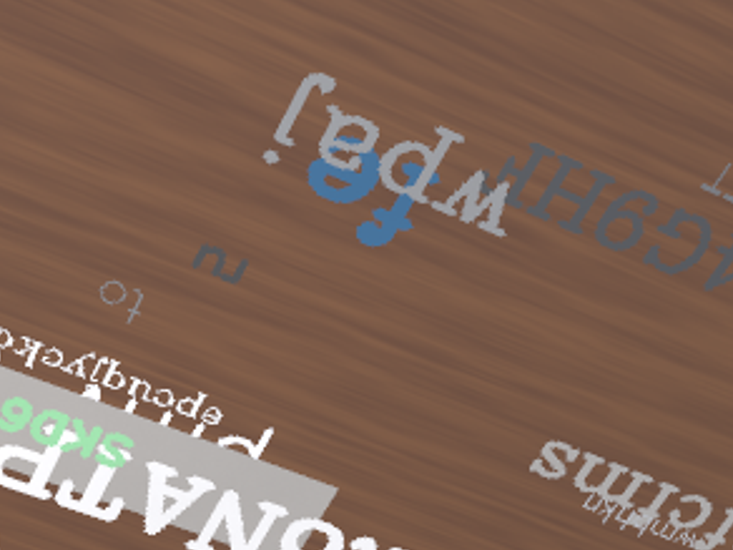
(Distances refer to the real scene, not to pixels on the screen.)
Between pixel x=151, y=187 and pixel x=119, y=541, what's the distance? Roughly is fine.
0.09 metres
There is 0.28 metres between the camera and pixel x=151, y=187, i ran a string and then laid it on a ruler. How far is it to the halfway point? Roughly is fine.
0.14 metres
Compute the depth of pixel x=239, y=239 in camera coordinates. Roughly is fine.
0.29 metres
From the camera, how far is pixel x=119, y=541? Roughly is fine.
0.33 metres
